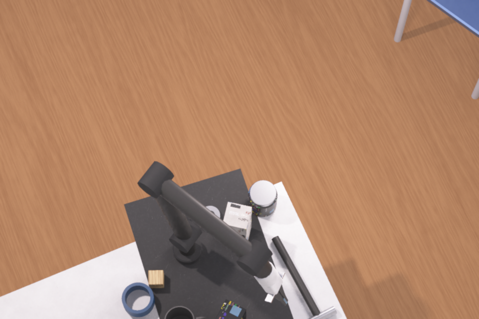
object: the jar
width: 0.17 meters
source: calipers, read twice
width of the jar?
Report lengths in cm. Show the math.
True span ≈ 17.0 cm, as given
There's nothing to calculate: the width is 17.0 cm.
